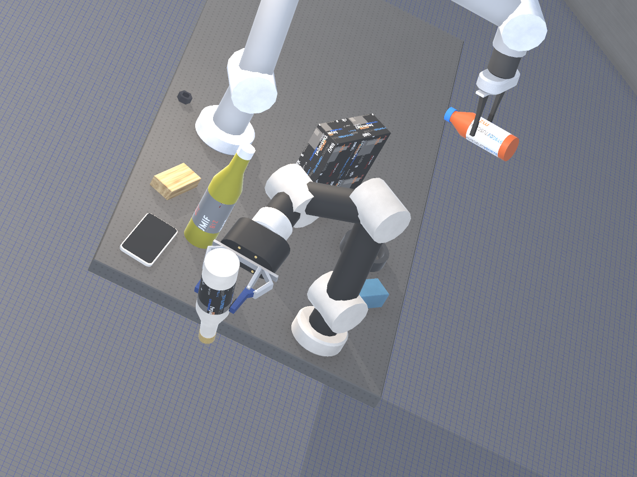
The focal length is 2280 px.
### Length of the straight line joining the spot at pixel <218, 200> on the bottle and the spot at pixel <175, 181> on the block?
roughly 0.18 meters

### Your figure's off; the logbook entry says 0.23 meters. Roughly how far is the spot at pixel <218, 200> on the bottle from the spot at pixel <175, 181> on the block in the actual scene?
0.23 meters

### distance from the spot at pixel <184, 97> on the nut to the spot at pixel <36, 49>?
roughly 1.77 meters

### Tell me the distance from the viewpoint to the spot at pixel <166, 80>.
roughly 7.82 meters

